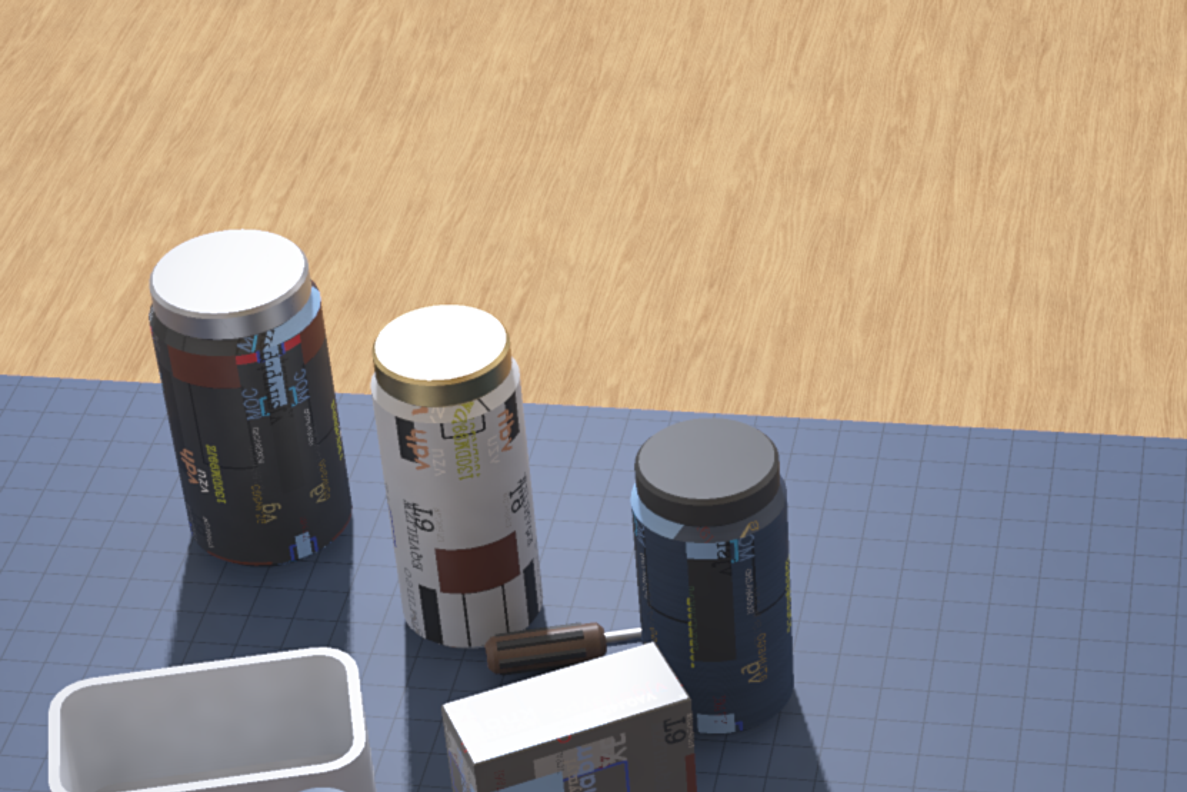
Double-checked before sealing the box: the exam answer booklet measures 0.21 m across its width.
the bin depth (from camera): 1.36 m
